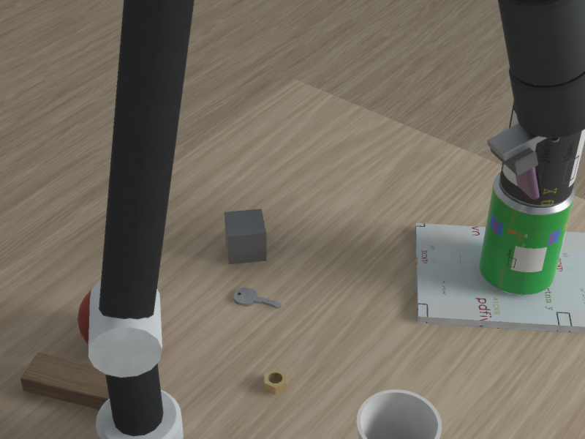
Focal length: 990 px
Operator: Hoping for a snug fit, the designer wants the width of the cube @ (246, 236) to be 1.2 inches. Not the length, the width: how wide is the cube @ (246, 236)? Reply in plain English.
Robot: In reality, the cube @ (246, 236) is 1.6 inches wide.
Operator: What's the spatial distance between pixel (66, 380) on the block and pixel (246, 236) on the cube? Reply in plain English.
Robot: The vector from pixel (66, 380) on the block to pixel (246, 236) on the cube has a length of 9.1 inches.
